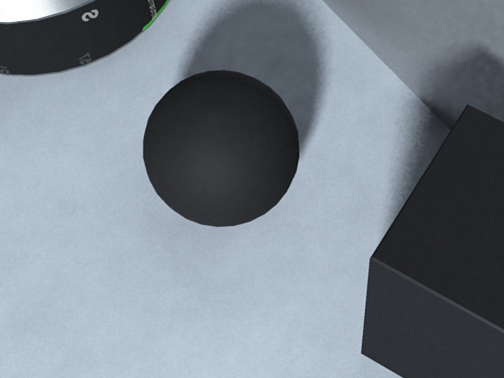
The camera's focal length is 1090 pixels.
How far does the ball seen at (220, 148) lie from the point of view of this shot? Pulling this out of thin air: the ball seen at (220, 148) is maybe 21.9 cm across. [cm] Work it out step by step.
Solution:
True span ≈ 3.8 cm
Endpoints: (143, 148), (298, 148)
Span in pixels = 298 - 143 = 155 px
Depth = focal length · true span / span in pixels = 1090 · 3.8 / 155 = 26.7 cm
